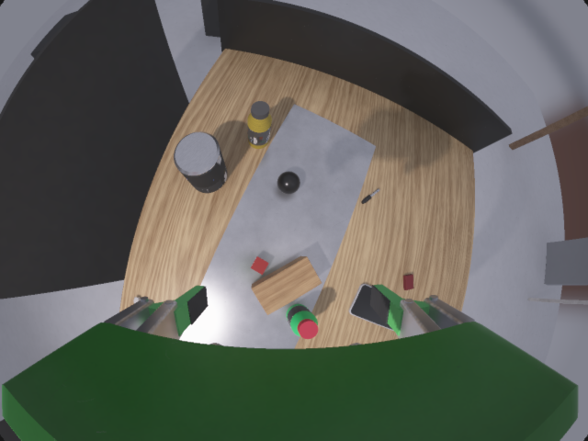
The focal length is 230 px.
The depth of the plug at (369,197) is 450 mm.
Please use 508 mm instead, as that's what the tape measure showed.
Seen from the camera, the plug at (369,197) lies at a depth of 508 mm.
